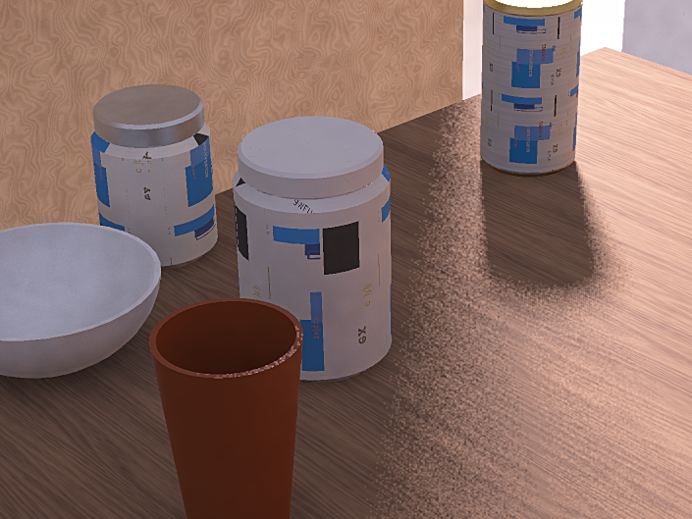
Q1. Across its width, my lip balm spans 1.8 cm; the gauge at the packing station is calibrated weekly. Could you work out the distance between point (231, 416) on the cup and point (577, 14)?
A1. approximately 46.5 cm

